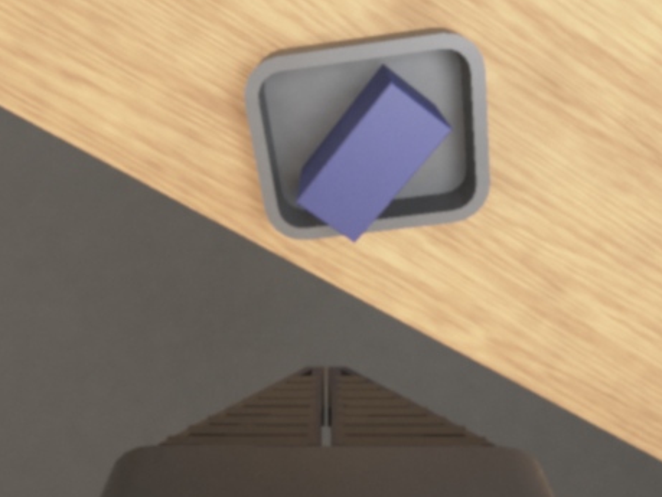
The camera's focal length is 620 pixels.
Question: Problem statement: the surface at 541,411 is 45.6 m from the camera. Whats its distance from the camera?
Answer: It looks closer to 45.6 centimetres, so I'd double-check that 45.6 m.

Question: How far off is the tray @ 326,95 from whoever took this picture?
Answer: Around 35.6 centimetres.

